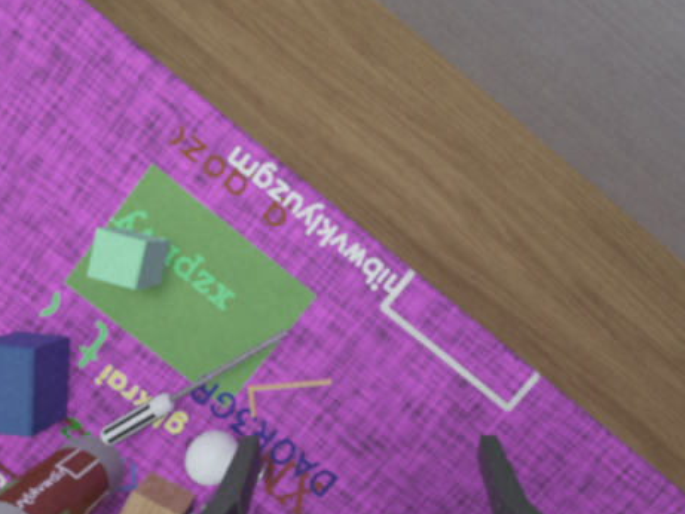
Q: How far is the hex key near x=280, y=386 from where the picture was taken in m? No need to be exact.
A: Approx. 0.26 meters.
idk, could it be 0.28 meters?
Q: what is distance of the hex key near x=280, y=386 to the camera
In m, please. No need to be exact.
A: Approx. 0.26 meters.
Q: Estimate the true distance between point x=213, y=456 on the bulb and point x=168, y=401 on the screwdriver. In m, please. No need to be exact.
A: Approx. 0.05 meters.
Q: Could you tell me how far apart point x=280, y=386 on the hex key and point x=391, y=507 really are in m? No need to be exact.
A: Approx. 0.11 meters.
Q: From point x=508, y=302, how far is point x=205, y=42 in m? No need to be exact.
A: Approx. 0.81 meters.
